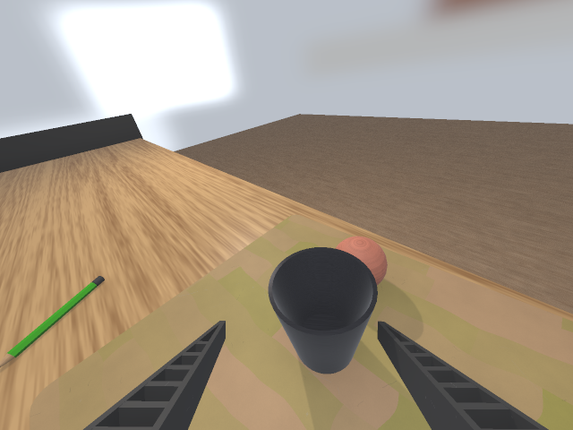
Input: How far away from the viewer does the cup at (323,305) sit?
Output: about 217 millimetres
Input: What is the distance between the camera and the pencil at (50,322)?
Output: about 254 millimetres
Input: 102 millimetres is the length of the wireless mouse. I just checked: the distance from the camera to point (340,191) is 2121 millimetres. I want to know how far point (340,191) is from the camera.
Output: 2121 millimetres
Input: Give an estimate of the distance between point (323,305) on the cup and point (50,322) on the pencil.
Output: about 321 millimetres
